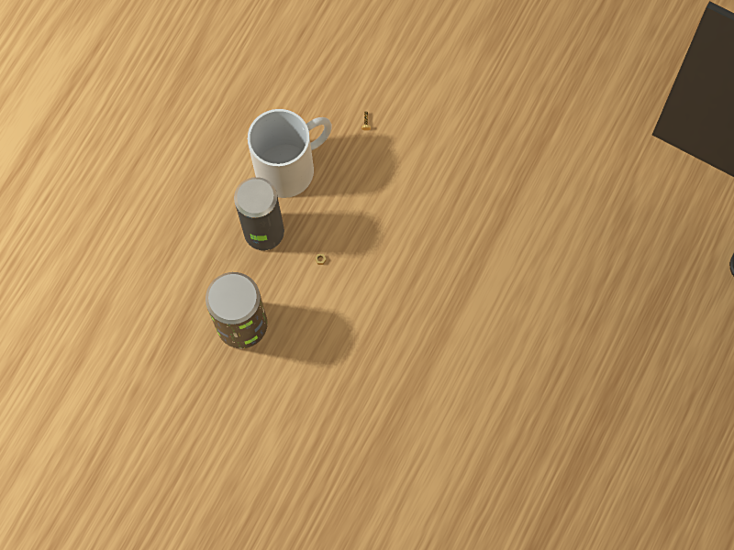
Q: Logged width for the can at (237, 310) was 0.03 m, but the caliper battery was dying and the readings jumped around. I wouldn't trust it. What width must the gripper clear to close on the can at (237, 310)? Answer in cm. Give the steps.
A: Depth ≈ 176.5 cm
Endpoints: (211, 318), (262, 301)
Span in pixels = sqrt((262 - 211)^2 + (318 - 301)^2) = 54 px
Focal length ≈ 1470 px
Real span = depth * span in pixels / focal length = 176.5 * 54 / 1470 = 6.5 cm
